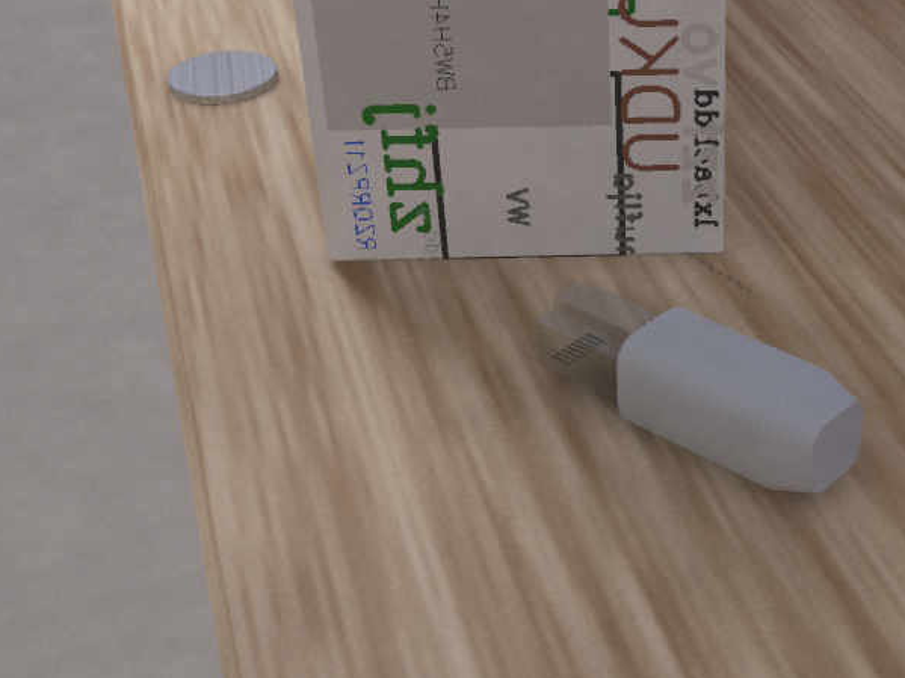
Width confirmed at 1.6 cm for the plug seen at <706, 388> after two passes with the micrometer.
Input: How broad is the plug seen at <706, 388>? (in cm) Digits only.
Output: 1.6
